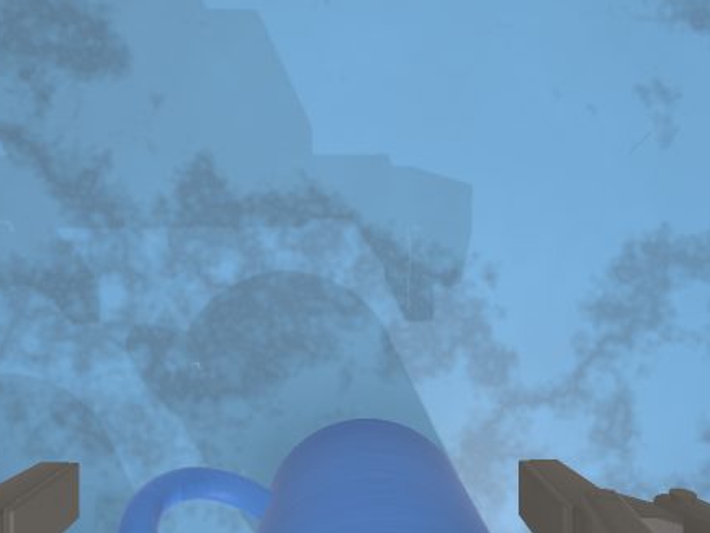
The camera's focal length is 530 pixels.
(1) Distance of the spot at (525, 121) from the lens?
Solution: 20.2 cm.
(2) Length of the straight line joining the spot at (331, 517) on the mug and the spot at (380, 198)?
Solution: 11.4 cm.
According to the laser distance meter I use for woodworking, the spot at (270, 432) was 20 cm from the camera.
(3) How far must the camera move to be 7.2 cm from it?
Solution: 12.8 cm.
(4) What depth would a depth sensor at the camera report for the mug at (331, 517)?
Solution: 12.8 cm.
